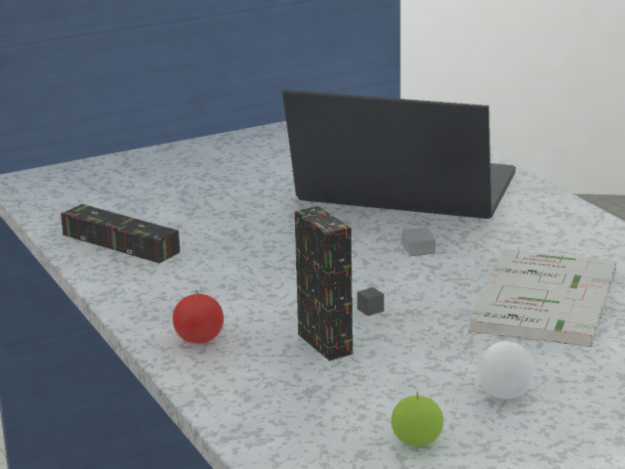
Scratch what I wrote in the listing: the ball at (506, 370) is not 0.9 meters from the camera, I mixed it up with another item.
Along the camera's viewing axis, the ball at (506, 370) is 1.7 meters out.
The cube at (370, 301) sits 2 meters from the camera.
